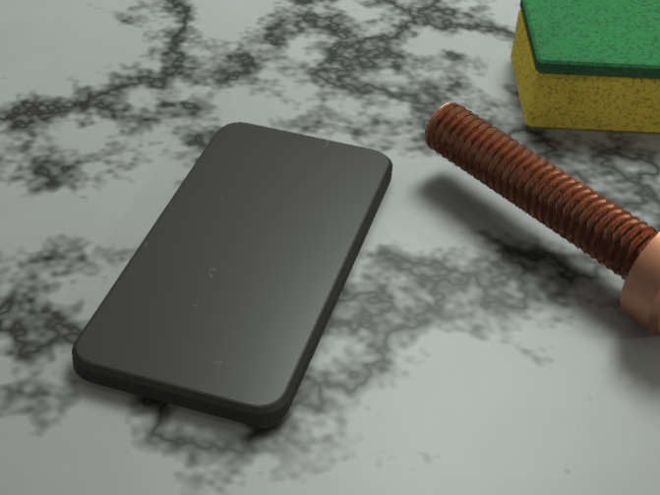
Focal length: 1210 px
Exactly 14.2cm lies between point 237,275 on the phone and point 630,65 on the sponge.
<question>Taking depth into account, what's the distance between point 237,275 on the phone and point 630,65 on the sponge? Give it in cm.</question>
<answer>14.2 cm</answer>
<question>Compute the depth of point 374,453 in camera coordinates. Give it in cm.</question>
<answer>27.3 cm</answer>
